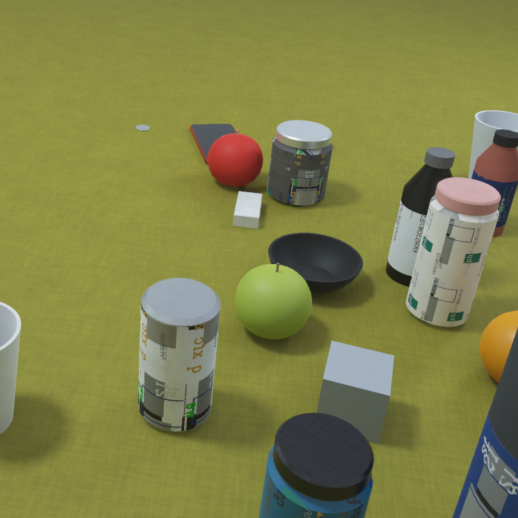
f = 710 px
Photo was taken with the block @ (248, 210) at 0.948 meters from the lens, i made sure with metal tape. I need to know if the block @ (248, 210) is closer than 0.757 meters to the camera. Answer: No.
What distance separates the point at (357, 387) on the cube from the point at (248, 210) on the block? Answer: It comes to 0.385 meters.
